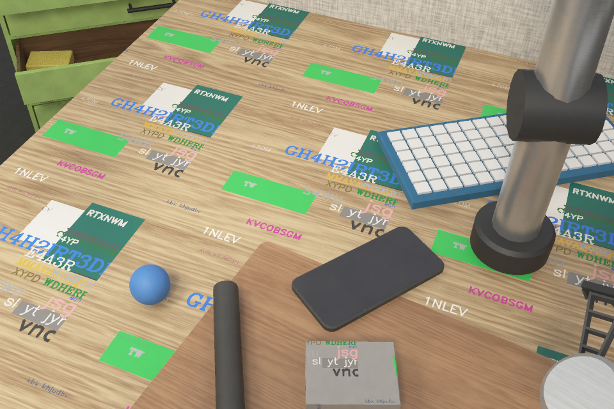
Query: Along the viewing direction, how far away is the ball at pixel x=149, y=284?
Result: 0.674 m
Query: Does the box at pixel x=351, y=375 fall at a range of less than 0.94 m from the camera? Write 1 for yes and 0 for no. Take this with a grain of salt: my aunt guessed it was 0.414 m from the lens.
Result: 1
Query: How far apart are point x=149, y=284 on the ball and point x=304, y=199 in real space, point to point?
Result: 0.217 m
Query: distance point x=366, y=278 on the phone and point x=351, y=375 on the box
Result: 0.129 m
